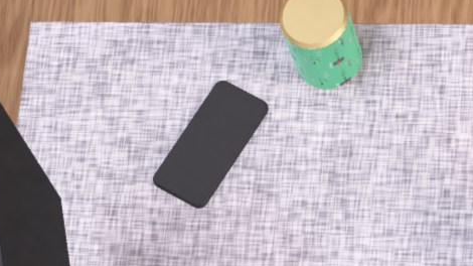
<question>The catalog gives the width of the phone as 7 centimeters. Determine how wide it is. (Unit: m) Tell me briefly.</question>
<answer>Based on your figure, 0.07 m.</answer>
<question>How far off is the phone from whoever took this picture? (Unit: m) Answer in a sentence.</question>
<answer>It's 3.09 m away.</answer>
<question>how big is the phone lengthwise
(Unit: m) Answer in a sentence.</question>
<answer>It's 0.15 m long.</answer>
